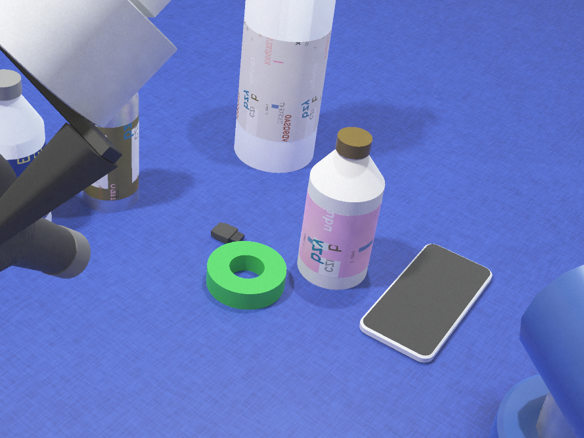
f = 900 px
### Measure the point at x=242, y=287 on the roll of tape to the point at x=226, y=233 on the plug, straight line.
8.9 centimetres

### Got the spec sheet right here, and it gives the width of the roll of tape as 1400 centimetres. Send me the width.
I think there's been a mix-up: it looks like 7 centimetres, not 1400 centimetres.

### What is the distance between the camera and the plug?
86.3 centimetres

